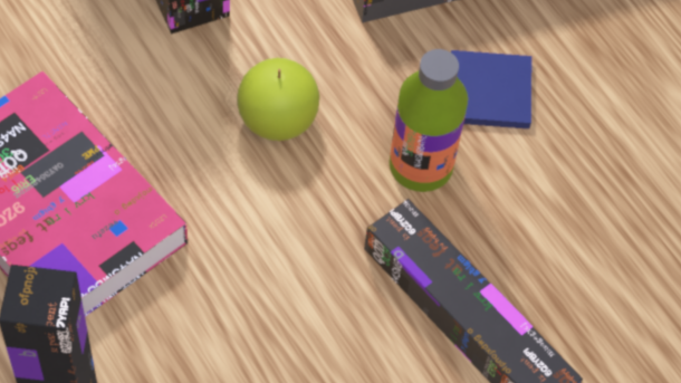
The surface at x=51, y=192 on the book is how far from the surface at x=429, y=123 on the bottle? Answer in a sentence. It comes to 0.31 m.
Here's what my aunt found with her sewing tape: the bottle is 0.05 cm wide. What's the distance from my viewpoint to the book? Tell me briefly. 1.33 m.
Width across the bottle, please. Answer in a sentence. About 0.05 m, going by the photo. Is 0.05 cm a typo?
